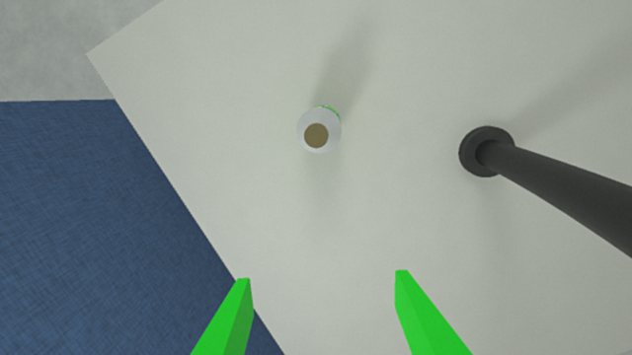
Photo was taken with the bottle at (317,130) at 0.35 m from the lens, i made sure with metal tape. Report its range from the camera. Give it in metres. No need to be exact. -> 0.35 m.
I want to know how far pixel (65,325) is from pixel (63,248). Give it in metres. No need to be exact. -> Approx. 0.12 m.
